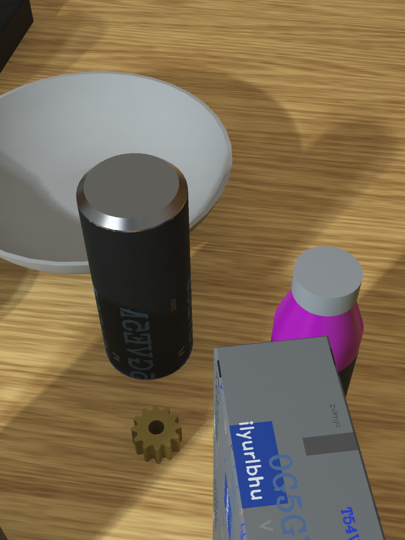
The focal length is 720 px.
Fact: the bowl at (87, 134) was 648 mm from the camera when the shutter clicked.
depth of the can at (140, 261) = 401 mm
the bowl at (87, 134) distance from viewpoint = 648 mm
